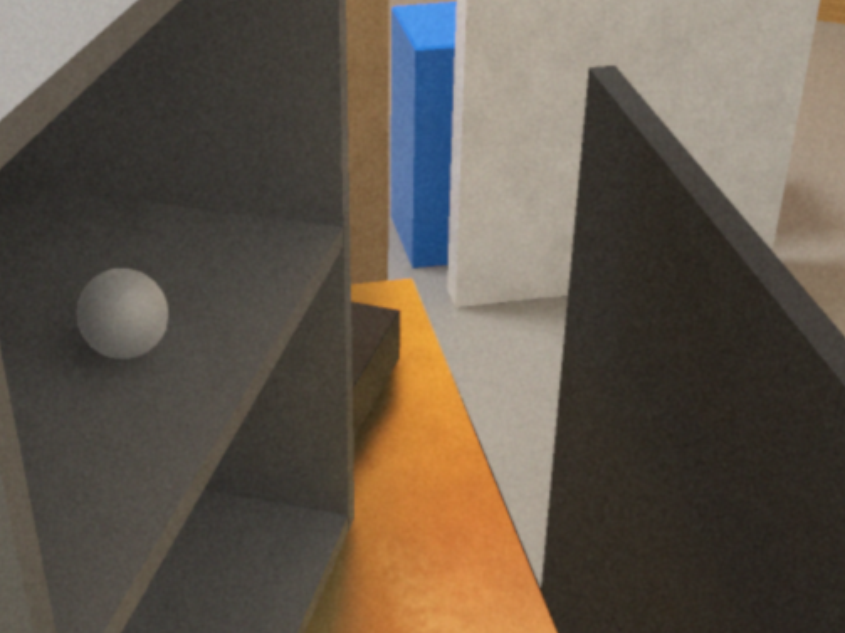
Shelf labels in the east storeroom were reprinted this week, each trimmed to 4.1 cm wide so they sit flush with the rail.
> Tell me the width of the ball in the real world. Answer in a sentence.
In reality, the ball is 3.8 cm wide.
